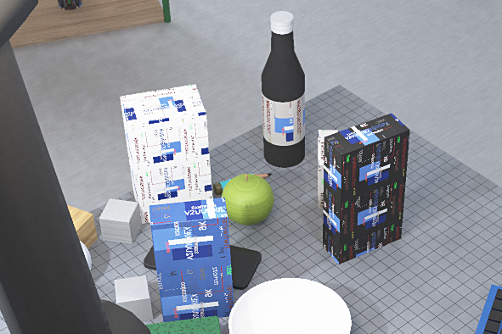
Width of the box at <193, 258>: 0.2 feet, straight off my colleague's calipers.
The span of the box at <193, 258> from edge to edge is 0.2 feet.
